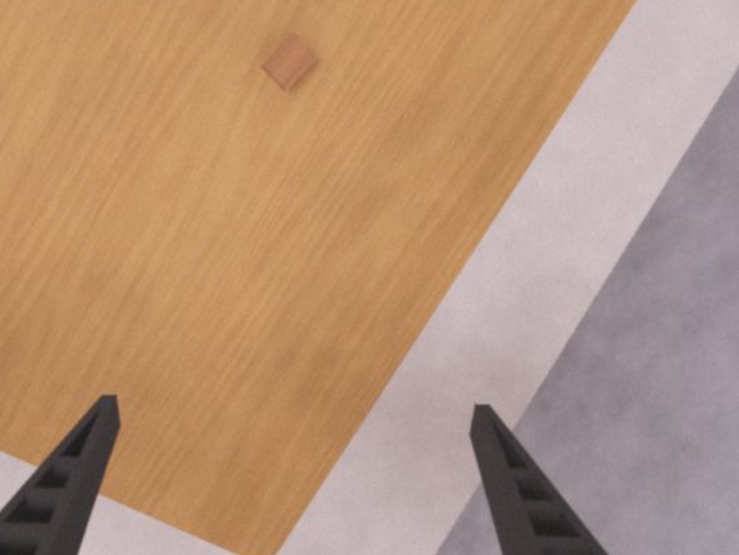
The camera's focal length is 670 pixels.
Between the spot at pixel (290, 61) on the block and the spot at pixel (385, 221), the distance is 11.2 cm.
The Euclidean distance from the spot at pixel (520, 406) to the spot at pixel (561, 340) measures 5.3 cm.
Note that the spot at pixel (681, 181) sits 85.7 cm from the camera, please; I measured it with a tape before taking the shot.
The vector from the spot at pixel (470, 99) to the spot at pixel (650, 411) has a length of 46.3 cm.
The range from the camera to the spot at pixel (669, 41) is 43.8 cm.
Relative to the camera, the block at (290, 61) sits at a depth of 37.3 cm.
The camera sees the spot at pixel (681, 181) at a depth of 85.7 cm.
